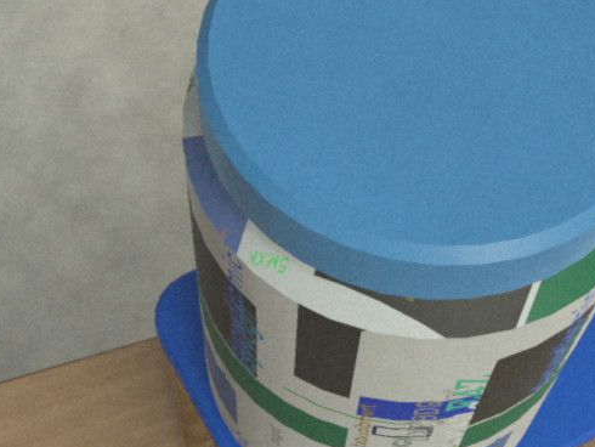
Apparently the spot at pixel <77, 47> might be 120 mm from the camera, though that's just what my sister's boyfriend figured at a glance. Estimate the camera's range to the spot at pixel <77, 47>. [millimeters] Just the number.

1237

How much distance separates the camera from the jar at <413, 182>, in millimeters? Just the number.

166

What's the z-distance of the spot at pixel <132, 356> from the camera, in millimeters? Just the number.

405

